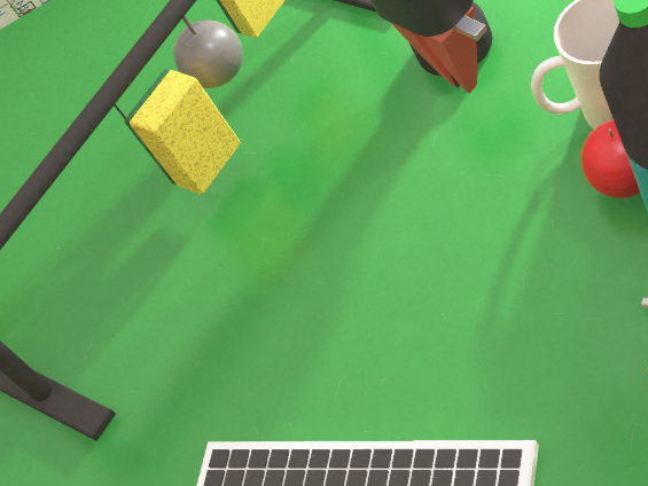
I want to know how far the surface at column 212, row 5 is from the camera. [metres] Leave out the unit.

1.67

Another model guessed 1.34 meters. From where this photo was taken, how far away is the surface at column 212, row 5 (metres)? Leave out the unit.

1.67

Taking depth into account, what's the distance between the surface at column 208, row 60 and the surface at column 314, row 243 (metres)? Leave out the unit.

0.2

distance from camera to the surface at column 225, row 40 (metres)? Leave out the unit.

1.45

